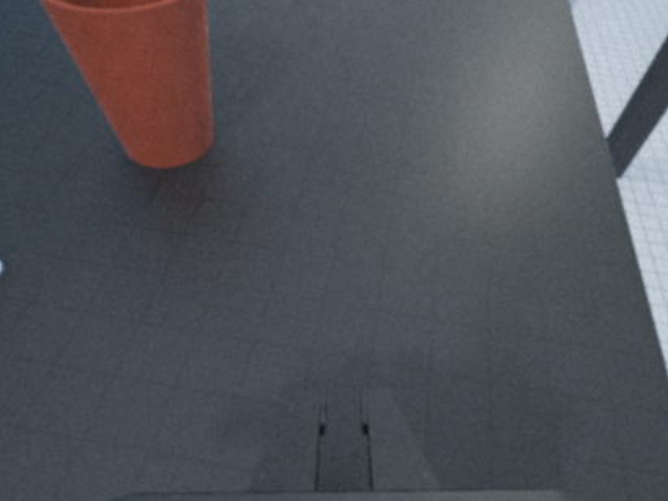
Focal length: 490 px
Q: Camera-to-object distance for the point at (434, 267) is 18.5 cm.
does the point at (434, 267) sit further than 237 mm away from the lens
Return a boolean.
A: false
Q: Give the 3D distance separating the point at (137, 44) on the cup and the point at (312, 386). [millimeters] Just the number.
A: 125
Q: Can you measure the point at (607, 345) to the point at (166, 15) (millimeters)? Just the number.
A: 185
